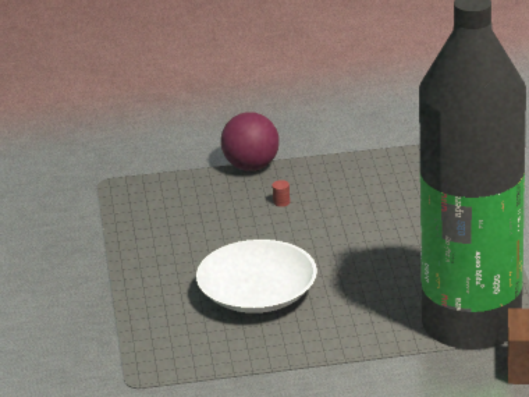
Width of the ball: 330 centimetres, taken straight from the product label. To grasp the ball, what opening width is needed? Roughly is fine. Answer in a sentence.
It looks closer to 6 centimetres, so I'd double-check that 330 centimetres.
